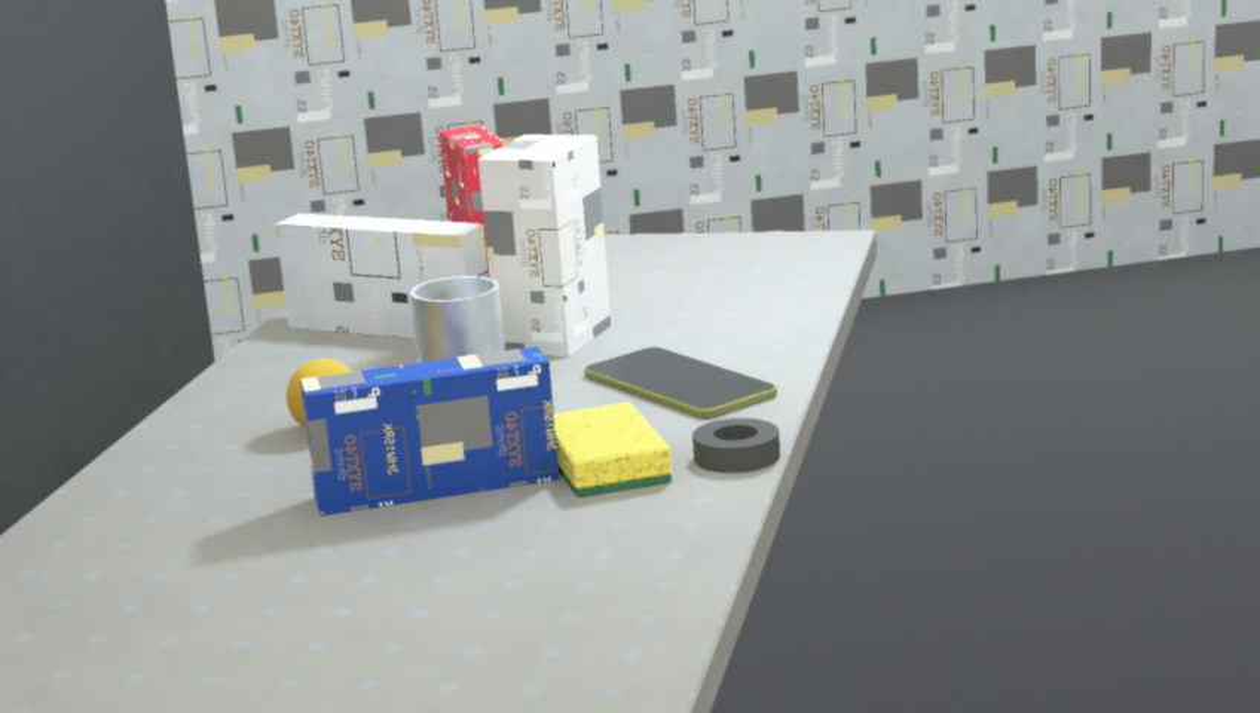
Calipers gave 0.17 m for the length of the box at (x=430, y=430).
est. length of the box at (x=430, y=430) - 0.17 m
